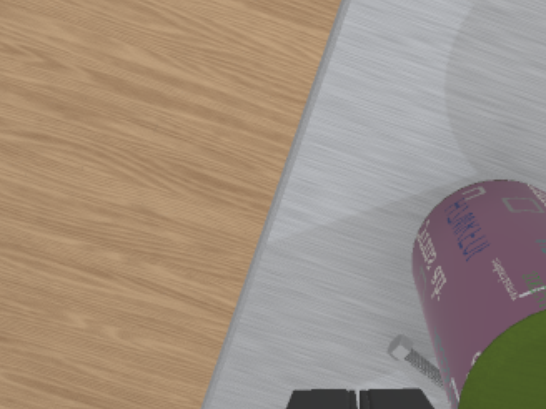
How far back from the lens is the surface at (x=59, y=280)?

129.2 cm.

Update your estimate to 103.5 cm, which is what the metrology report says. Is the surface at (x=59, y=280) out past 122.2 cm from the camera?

No.

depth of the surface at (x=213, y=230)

100.6 cm.

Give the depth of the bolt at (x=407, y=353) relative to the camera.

27.1 cm.

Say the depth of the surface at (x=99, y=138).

97.8 cm.

